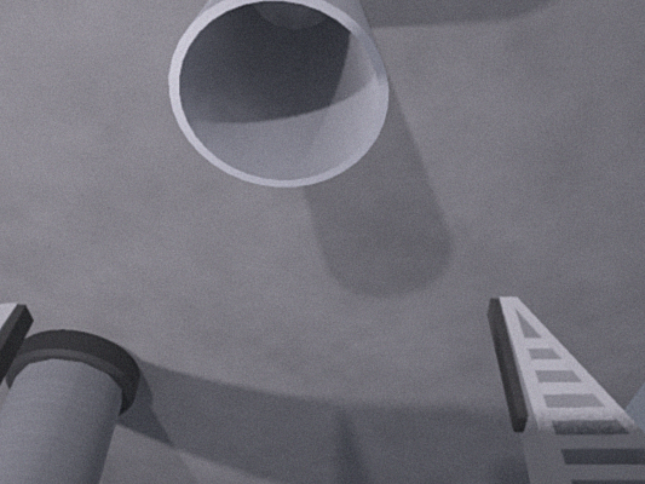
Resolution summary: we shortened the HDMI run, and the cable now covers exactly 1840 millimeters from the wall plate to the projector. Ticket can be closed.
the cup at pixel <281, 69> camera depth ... 264 millimeters
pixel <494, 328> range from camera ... 135 millimeters
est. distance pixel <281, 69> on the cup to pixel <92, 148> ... 132 millimeters
